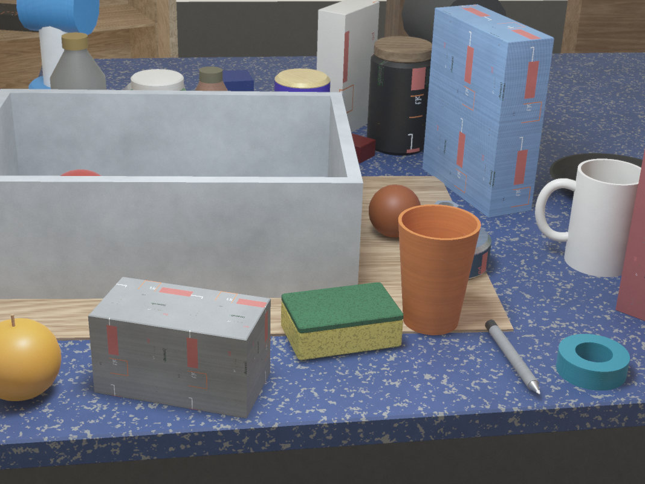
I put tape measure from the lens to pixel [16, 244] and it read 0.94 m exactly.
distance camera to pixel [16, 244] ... 0.94 m.
